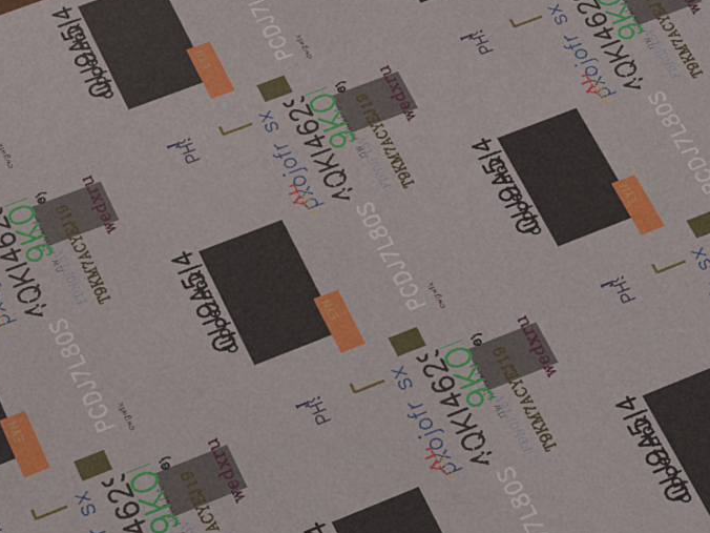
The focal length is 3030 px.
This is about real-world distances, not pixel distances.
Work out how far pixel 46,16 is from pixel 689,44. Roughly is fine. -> 11cm
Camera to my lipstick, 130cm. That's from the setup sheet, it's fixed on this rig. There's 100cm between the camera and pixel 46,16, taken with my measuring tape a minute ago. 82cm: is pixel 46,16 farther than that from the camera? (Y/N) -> Y
